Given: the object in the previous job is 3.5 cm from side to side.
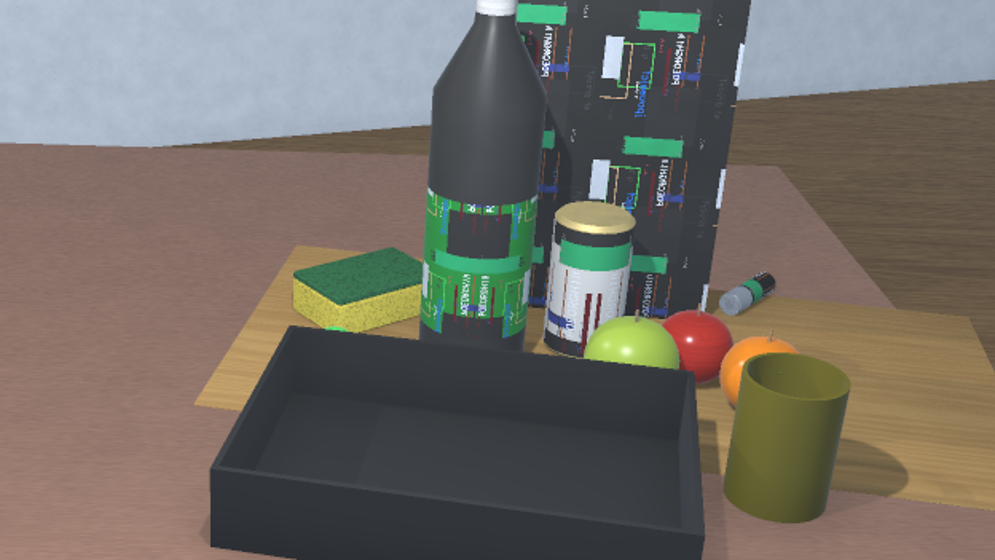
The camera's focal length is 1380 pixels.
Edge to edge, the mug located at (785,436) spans 7 cm.
